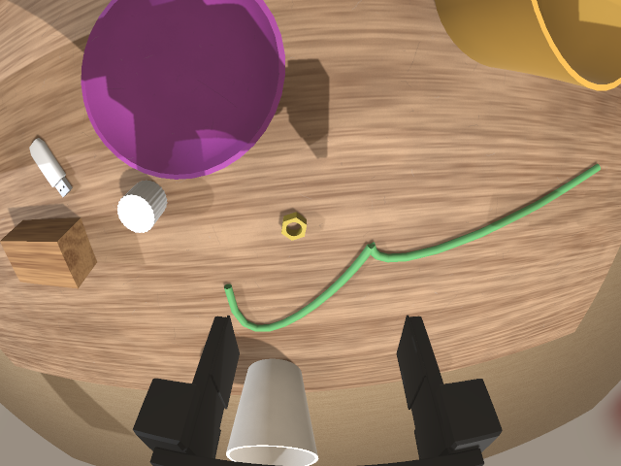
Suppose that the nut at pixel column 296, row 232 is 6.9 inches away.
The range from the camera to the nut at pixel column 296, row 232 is 6.9 inches.
